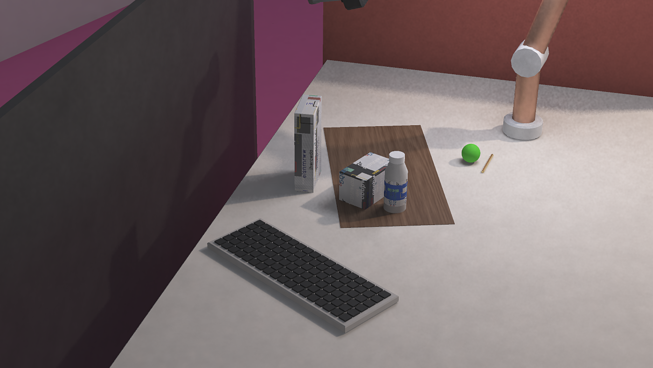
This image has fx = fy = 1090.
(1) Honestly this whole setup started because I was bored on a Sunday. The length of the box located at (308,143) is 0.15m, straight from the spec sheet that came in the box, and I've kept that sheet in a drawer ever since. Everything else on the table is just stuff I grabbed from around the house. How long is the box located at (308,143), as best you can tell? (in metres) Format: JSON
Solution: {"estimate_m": 0.15}
